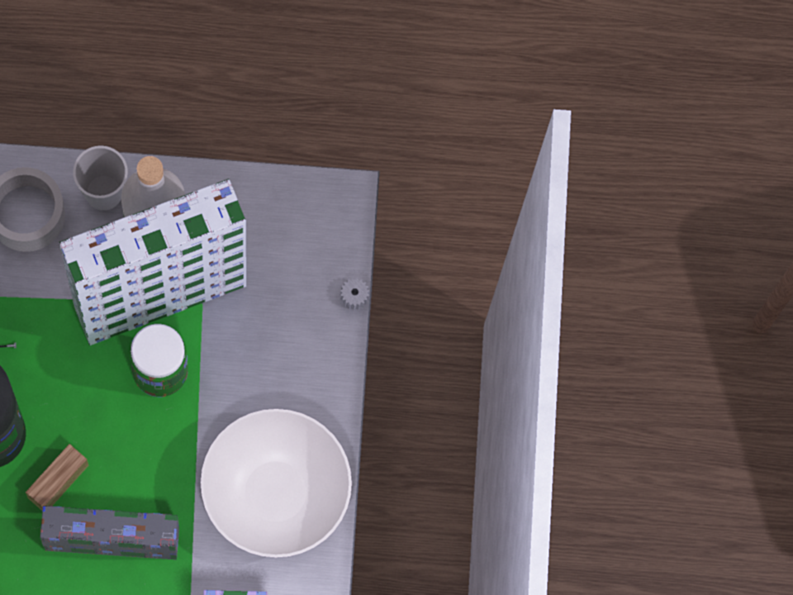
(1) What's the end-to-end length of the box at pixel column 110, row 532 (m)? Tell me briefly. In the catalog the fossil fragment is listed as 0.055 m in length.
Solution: About 0.16 m, I think.
